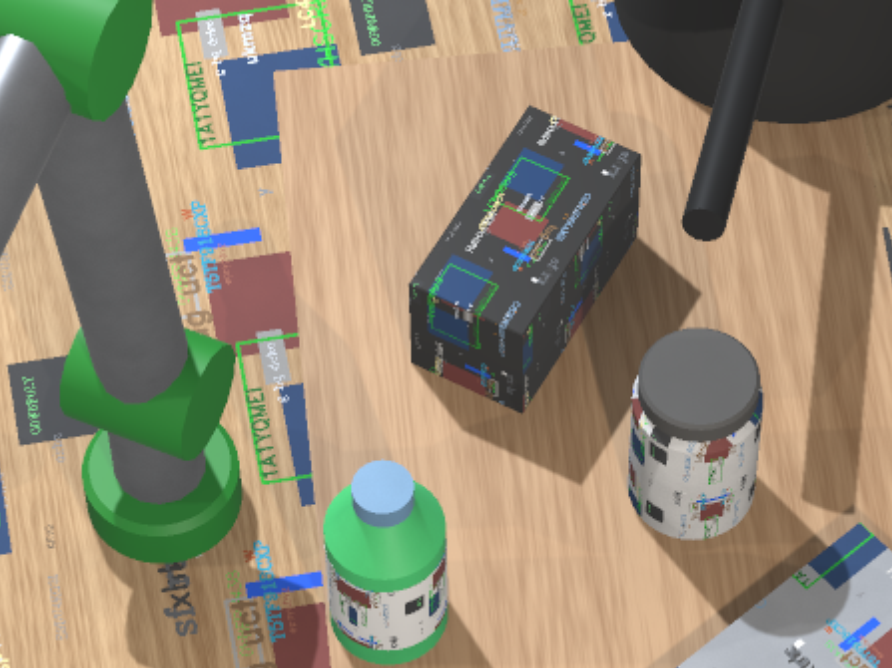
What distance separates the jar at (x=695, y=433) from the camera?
1.96 metres
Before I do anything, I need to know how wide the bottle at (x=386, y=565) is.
0.06 metres
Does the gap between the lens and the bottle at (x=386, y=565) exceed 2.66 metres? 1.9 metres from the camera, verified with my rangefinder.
no
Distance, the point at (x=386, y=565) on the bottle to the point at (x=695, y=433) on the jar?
0.16 metres
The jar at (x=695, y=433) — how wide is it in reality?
0.06 metres
